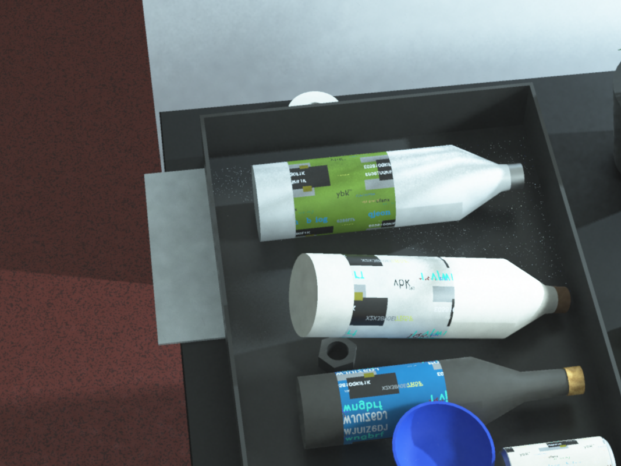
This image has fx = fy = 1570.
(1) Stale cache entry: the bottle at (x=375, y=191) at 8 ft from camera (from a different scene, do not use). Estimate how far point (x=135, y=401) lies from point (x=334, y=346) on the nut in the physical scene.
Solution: The vector from point (x=334, y=346) on the nut to point (x=135, y=401) has a length of 3 ft.
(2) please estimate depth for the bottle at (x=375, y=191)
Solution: The camera sees the bottle at (x=375, y=191) at a depth of 6 ft.
